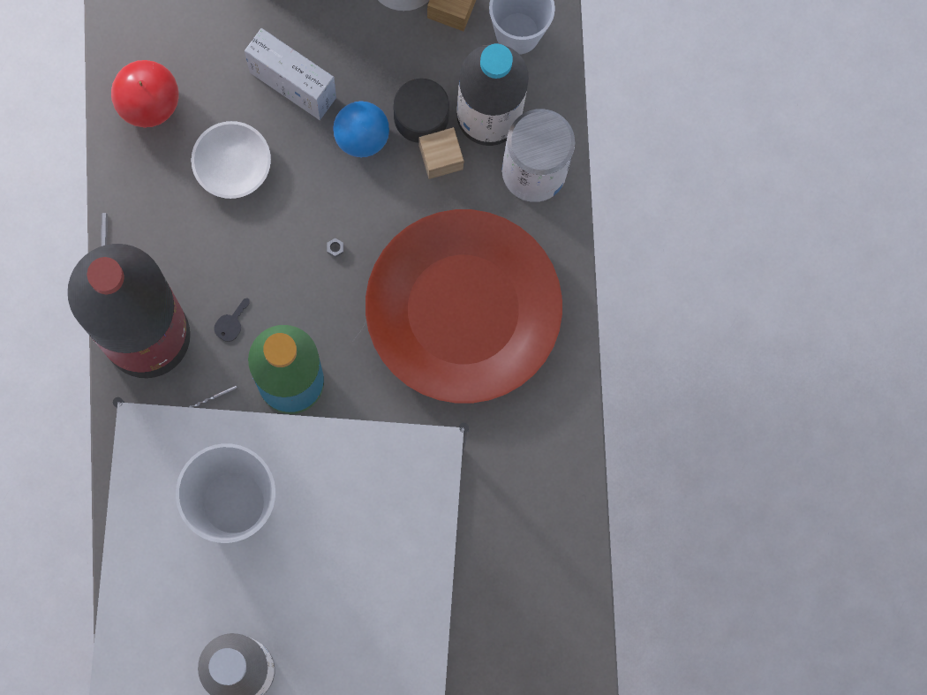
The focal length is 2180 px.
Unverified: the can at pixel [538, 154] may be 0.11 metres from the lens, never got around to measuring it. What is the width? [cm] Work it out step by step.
Distance: about 210.7 cm
Opposite edges: (505, 148), (569, 161)
Apparent span = sqrt((569 - 505)^2 + (161 - 148)^2) = 65 px
Real span = distance * apparent span / focal length = 210.7 * 65 / 2180 = 6.3 cm
